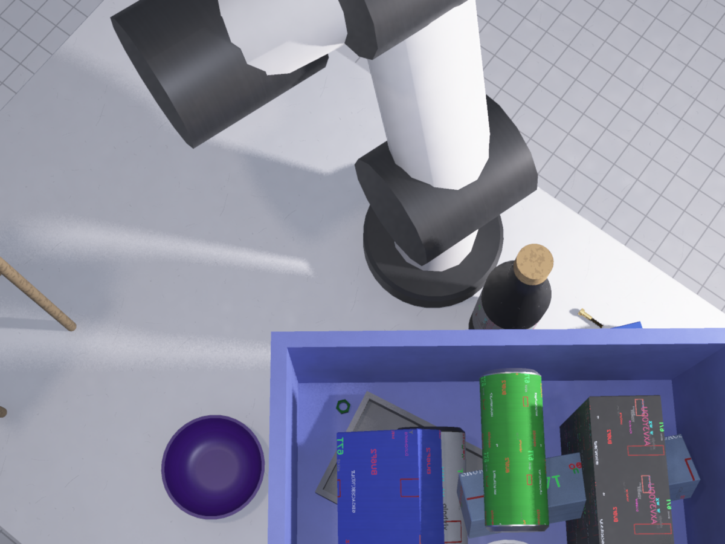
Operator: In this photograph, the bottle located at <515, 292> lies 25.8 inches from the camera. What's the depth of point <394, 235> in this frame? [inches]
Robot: about 27.4 inches
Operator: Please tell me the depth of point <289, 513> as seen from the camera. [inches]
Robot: about 26.1 inches
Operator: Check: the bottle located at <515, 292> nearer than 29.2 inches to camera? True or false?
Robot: true
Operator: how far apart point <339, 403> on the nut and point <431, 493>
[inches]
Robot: about 5 inches
